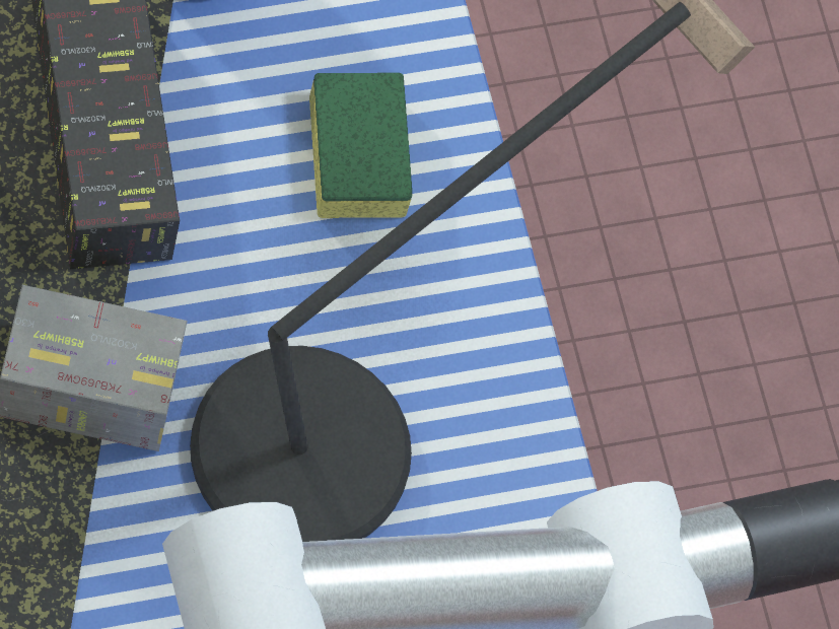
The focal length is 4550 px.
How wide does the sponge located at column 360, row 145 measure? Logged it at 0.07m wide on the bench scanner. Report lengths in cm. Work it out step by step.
Actual span = 7.0 cm (as stated)
No estimate is needed, so the answer is 7.0 cm.
